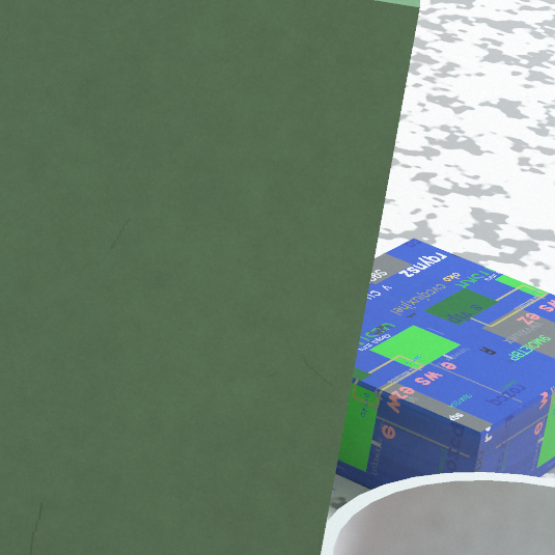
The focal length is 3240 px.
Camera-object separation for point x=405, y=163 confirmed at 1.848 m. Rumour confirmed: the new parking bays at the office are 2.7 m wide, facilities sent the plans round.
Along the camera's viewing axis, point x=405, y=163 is 1.848 m out.
